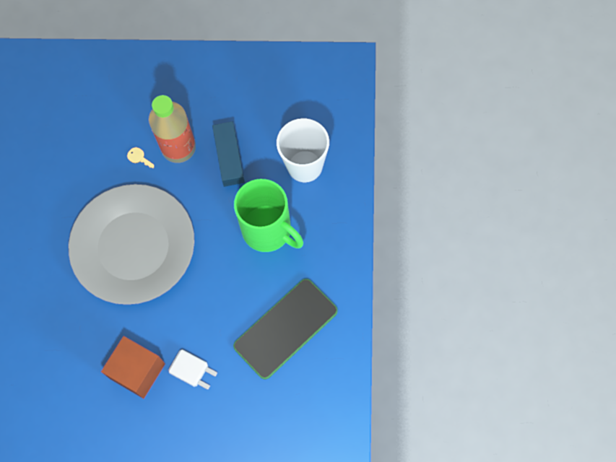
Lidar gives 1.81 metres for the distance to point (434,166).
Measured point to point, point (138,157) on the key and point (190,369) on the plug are 0.28 metres apart.
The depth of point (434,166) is 1.81 metres.
